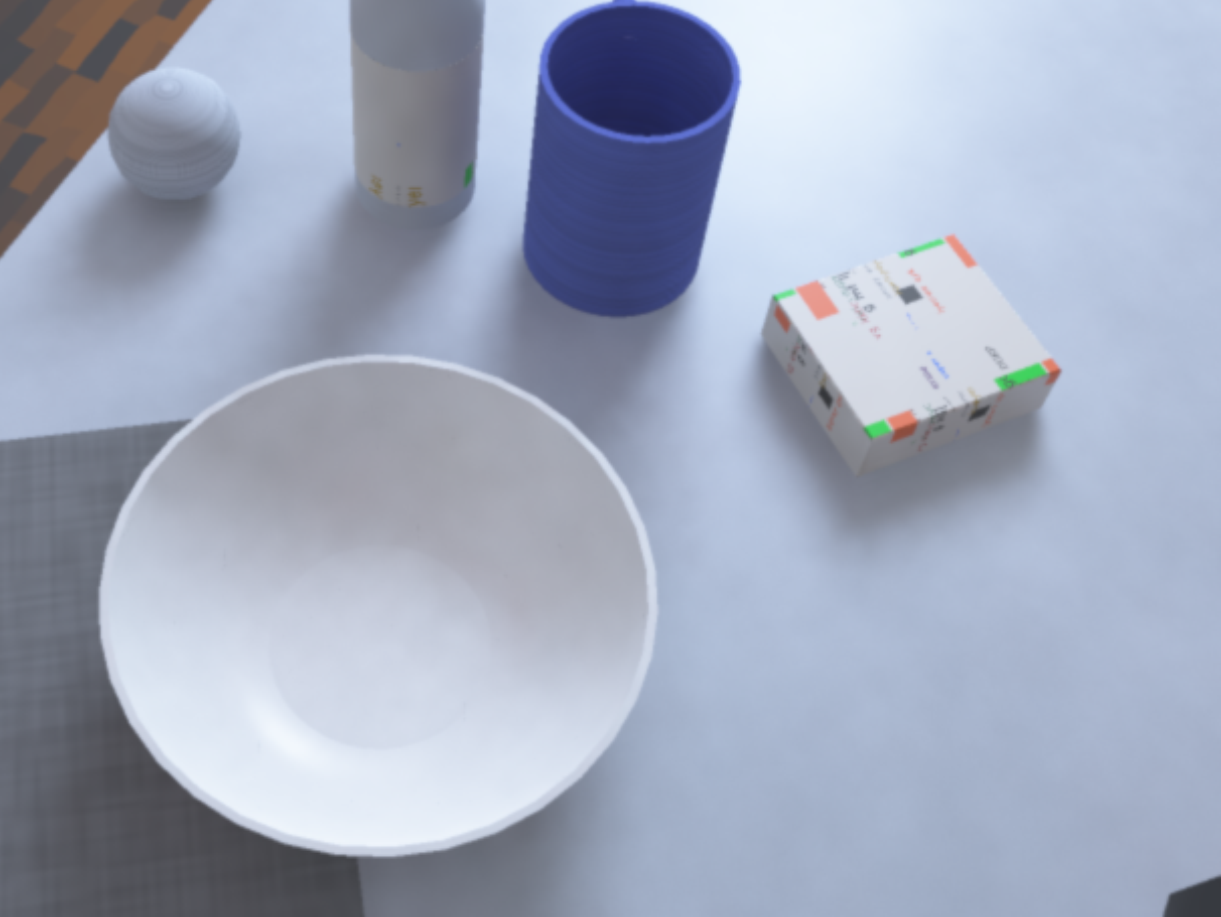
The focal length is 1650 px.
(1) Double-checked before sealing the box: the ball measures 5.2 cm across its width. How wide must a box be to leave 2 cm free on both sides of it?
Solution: 9.2 cm
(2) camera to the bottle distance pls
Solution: 60.5 cm
